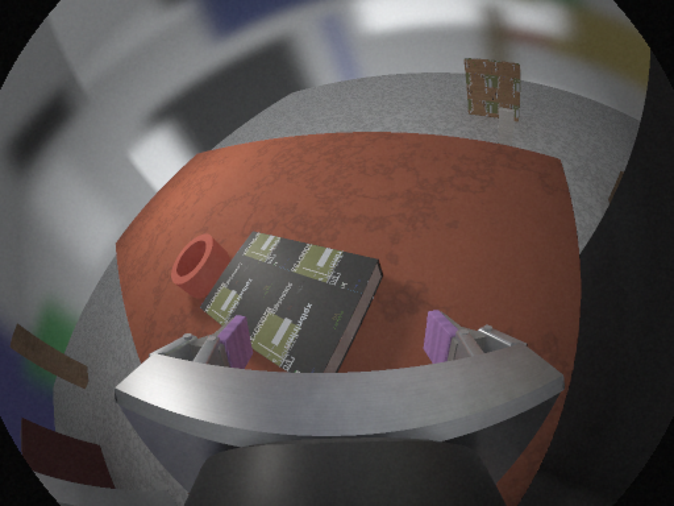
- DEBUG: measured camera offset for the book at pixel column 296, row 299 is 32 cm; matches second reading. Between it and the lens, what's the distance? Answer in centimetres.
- 32 cm
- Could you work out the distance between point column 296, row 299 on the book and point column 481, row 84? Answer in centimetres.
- 308.9 cm
